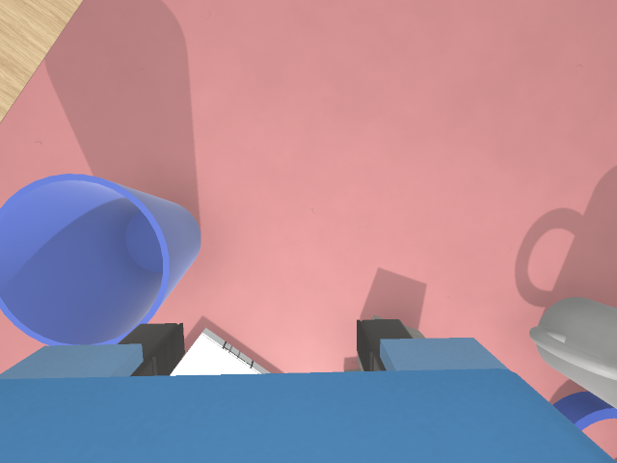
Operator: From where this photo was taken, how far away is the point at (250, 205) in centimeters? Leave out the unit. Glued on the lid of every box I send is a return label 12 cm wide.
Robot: 26.8
